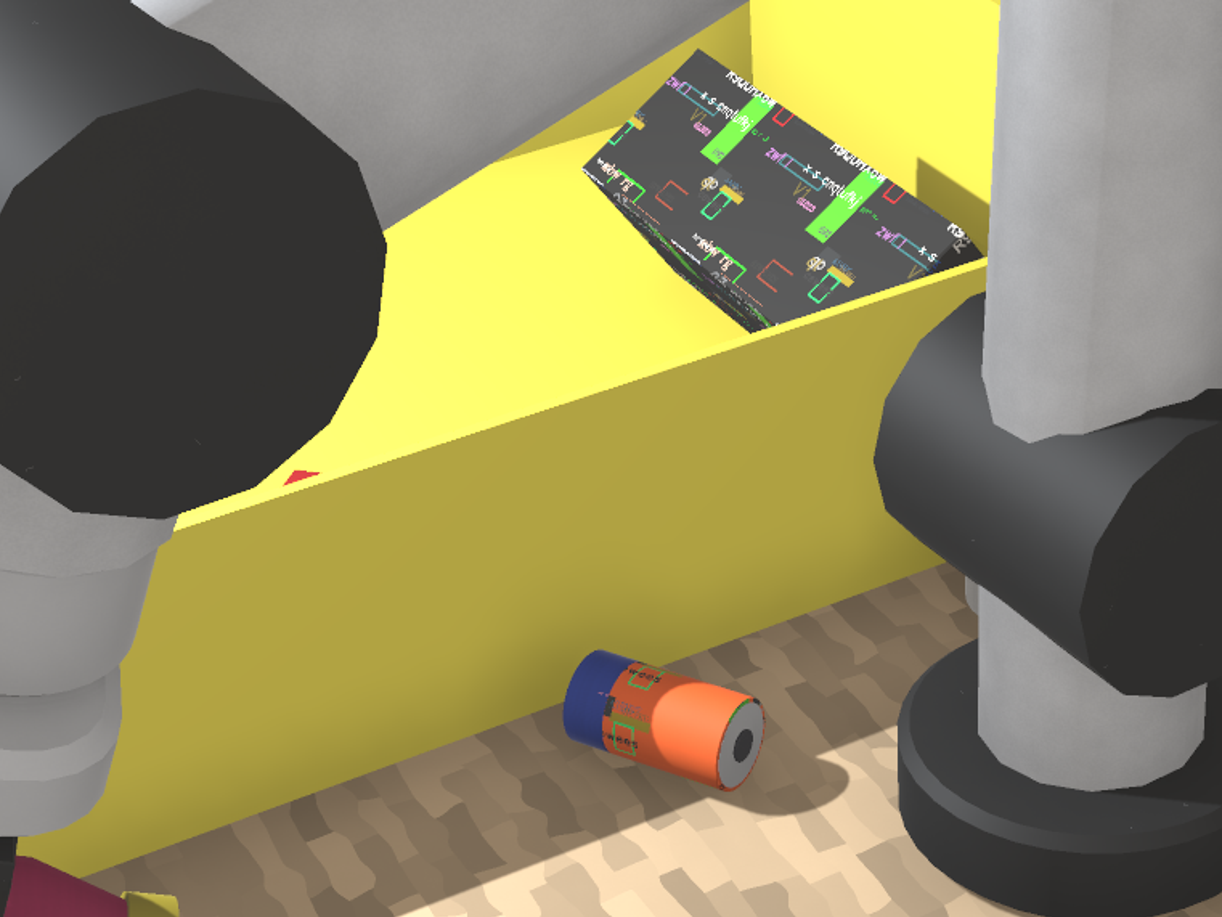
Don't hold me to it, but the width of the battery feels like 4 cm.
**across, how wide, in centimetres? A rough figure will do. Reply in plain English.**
I'd put it at 3 cm.

